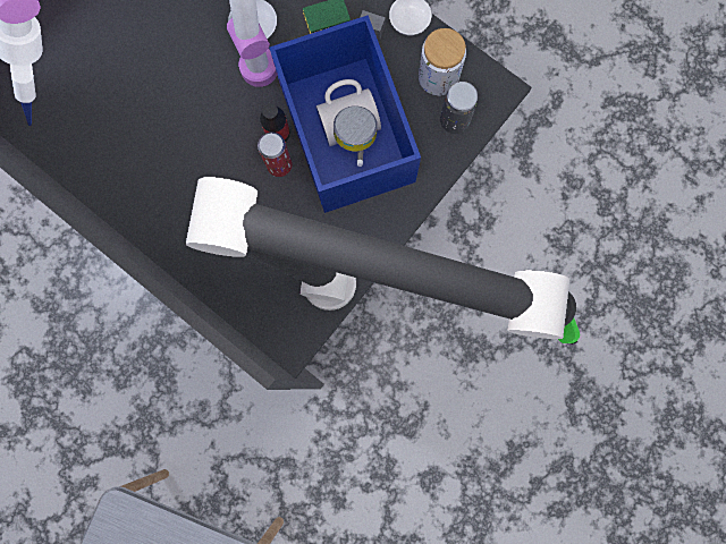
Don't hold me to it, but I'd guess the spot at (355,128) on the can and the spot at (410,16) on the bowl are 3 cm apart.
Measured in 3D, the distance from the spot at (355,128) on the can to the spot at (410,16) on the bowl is 35 cm.
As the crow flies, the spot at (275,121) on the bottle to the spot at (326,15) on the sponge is 29 cm.
